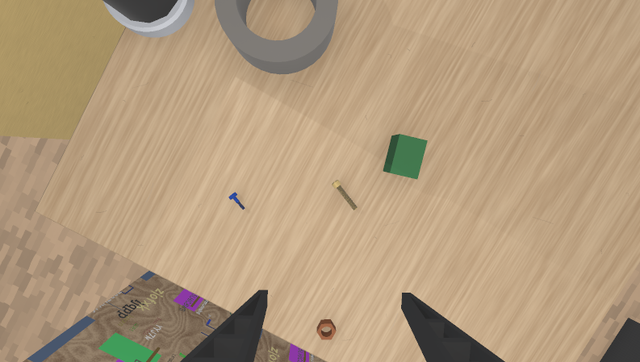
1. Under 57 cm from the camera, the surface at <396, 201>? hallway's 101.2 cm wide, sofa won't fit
yes
